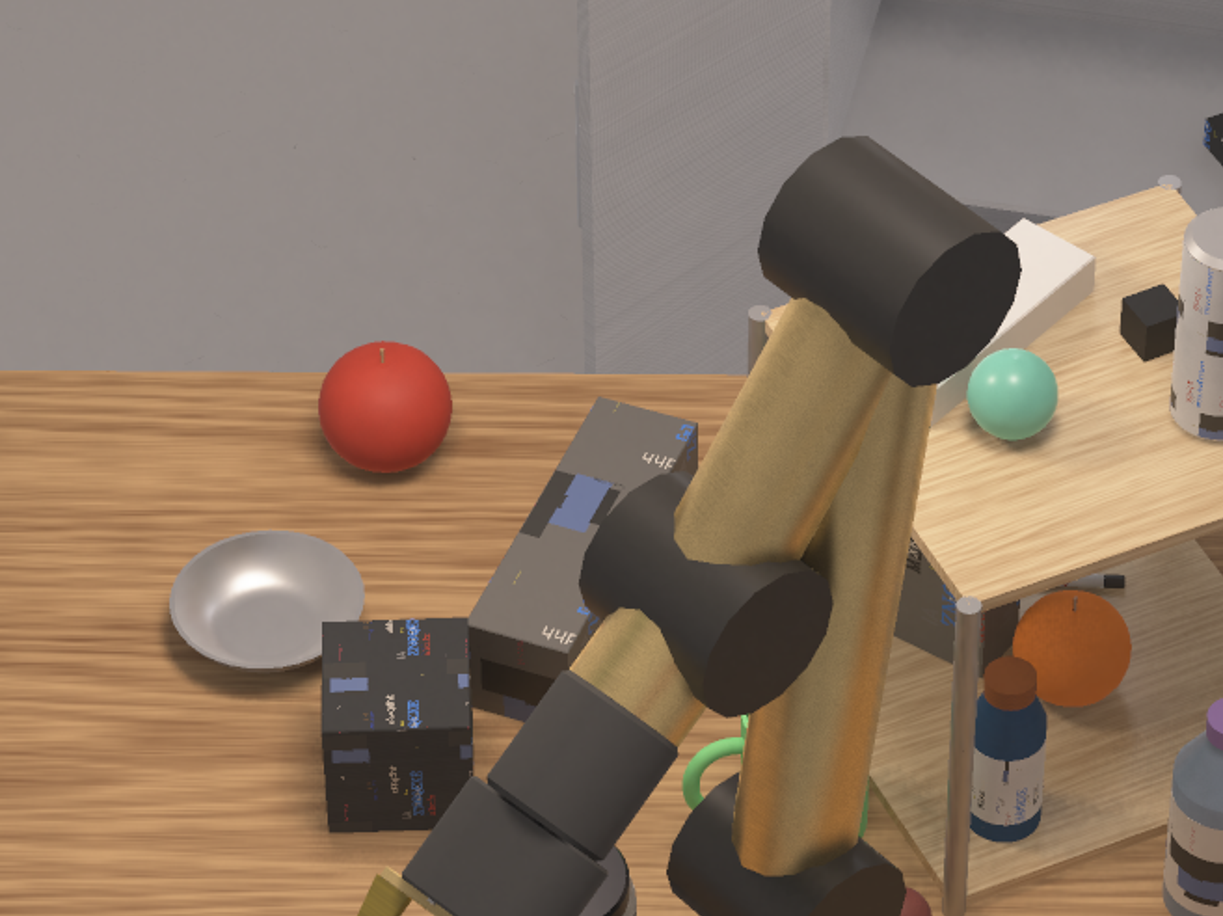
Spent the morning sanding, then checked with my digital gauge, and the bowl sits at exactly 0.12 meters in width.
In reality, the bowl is 0.12 meters wide.
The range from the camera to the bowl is 3.26 meters.
